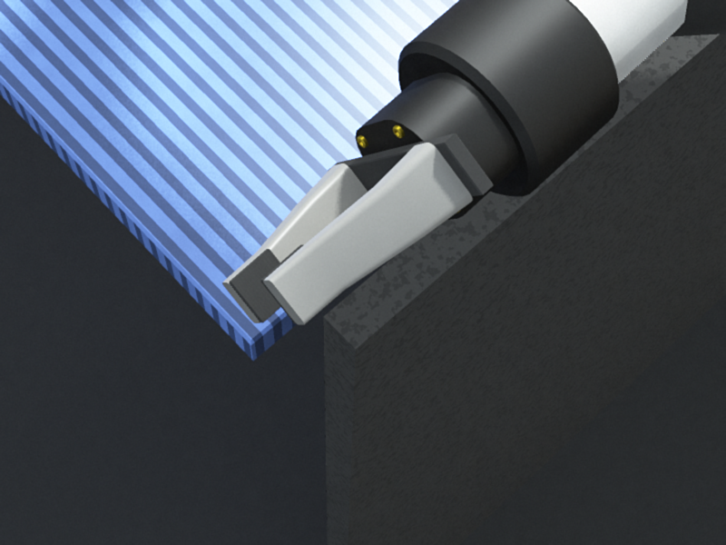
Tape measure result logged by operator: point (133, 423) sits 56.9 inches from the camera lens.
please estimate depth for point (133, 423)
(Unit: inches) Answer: 56.9
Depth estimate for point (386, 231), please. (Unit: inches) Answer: 19.7
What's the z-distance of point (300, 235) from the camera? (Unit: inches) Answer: 22
